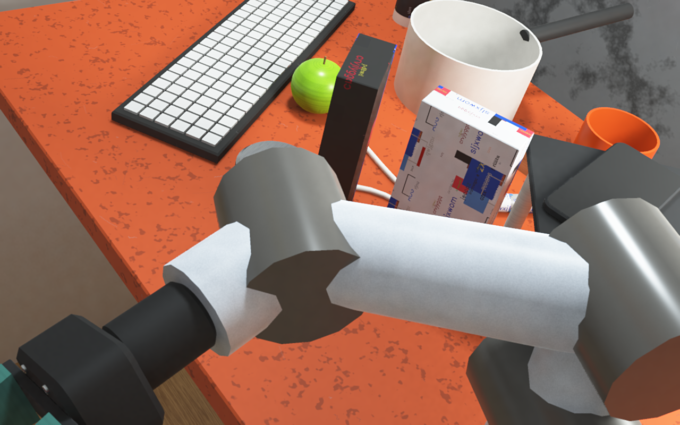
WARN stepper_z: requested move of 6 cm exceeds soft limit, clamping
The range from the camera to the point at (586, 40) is 137 cm.
